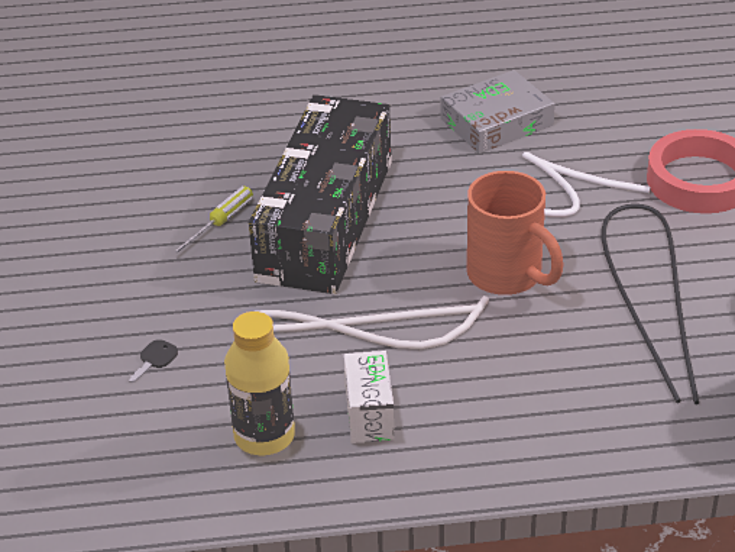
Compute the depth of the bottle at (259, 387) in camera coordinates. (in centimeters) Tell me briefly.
117.6 centimetres.
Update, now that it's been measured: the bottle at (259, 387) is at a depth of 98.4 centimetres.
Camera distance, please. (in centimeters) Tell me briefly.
That's 98.4 centimetres.
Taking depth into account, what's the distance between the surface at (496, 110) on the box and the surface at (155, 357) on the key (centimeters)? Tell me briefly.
It comes to 36.4 centimetres.
